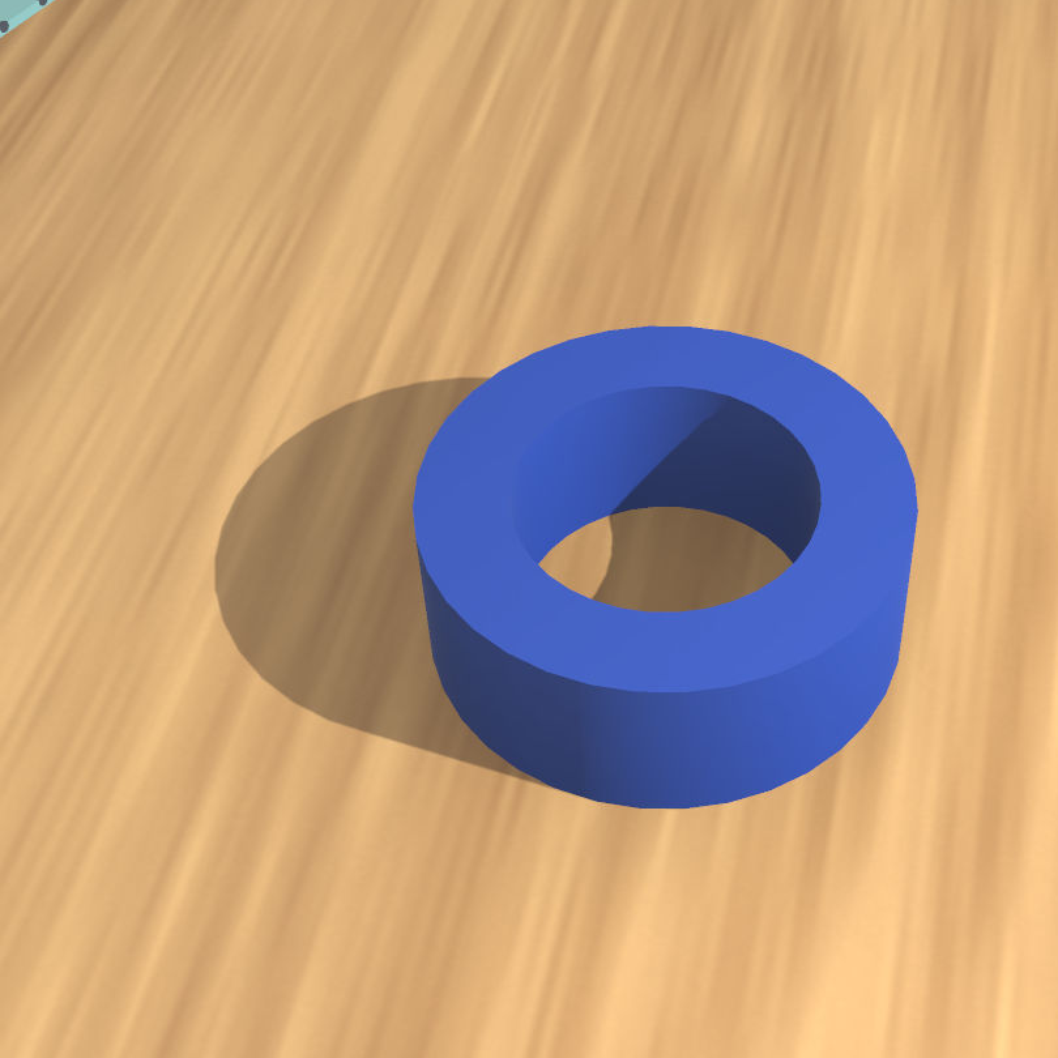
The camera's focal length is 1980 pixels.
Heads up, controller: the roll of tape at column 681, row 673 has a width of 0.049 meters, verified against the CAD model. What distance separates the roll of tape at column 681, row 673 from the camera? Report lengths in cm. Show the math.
Real size = 4.9 cm (as stated)
Edge pixels: (419, 567), (909, 567)
Size in the image = 909 - 419 = 490 px
Depth = focal length * real size / size in the image = 1980 * 4.9 / 490 = 19.8 cm
